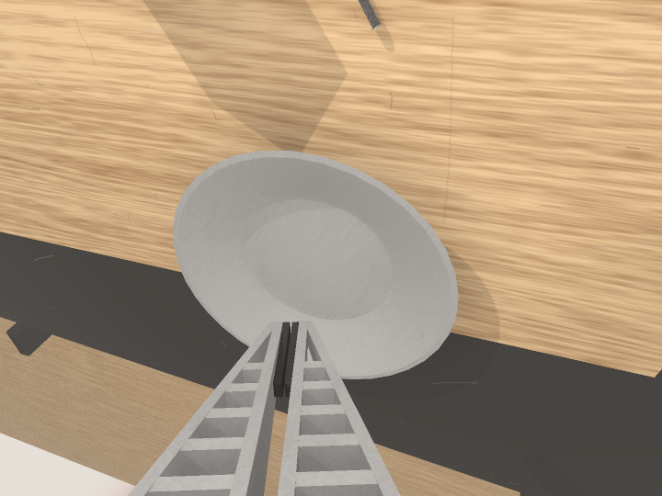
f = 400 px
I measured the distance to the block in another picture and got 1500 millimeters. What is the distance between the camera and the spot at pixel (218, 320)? around 244 millimeters
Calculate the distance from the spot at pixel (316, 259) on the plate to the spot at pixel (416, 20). around 120 millimeters
